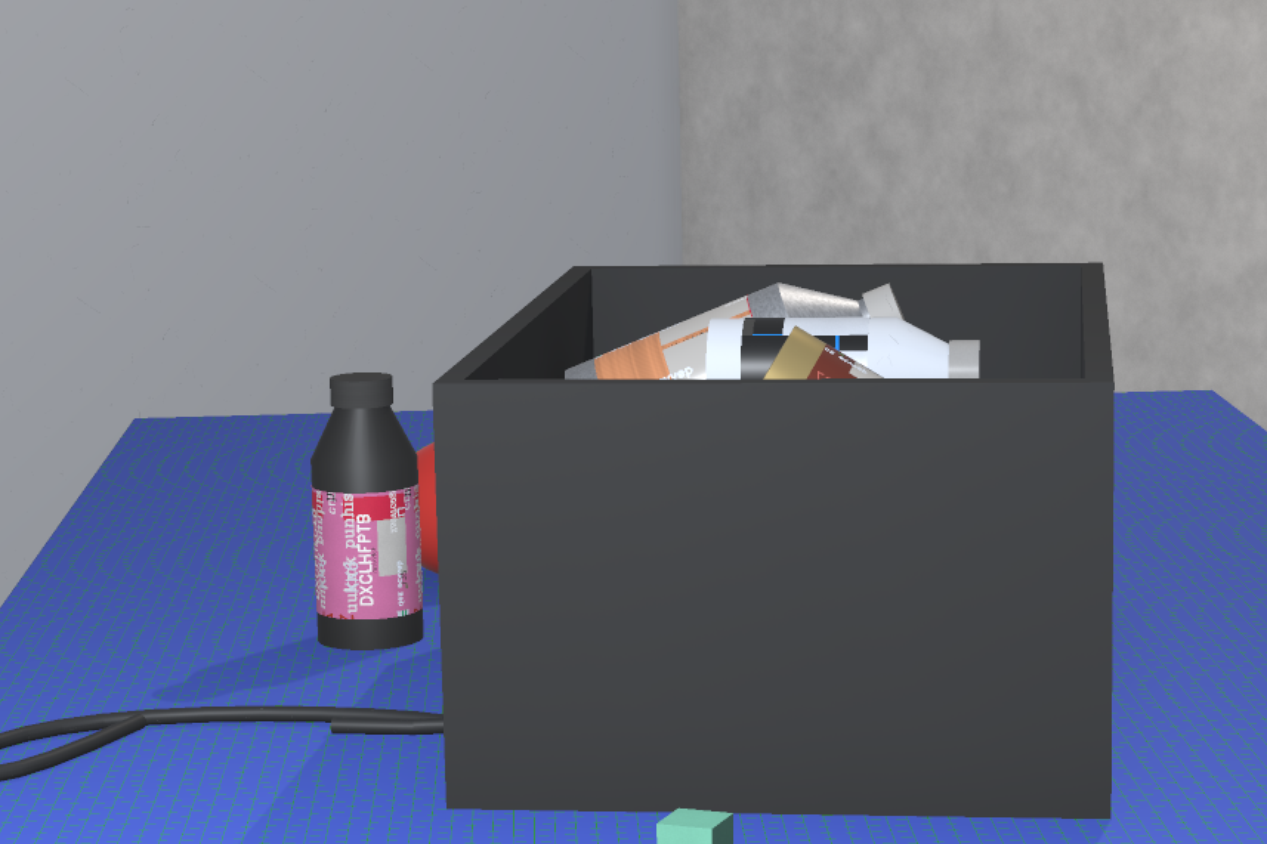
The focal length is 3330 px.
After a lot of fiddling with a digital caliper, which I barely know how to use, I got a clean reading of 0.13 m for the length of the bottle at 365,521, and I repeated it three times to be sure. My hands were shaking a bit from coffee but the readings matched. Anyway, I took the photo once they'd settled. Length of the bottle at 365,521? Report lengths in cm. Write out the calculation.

True span ≈ 13.0 cm (from the question)
Answer: 13.0 cm
